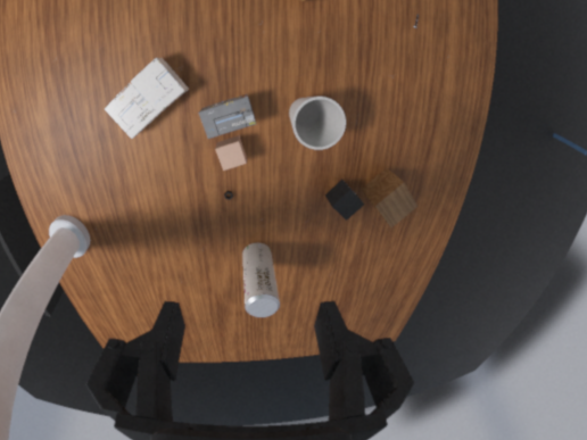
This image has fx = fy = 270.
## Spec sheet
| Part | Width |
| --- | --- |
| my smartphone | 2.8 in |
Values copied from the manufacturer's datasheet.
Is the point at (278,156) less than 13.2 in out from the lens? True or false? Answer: false
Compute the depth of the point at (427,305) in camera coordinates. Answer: Roughly 85.5 in.
